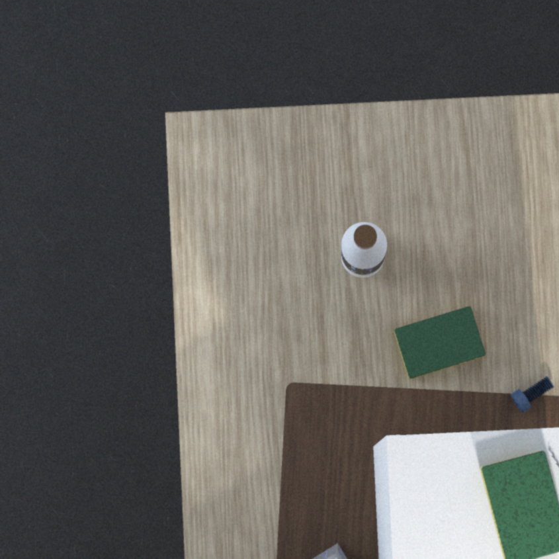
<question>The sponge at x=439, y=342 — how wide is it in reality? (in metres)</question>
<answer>0.07 m</answer>
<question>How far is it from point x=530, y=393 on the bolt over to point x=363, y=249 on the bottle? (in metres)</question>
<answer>0.34 m</answer>
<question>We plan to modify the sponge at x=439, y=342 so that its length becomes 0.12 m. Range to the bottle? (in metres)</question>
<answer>2.57 m</answer>
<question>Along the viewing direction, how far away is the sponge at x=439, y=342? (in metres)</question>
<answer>2.74 m</answer>
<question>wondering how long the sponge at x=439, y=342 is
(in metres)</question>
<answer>0.11 m</answer>
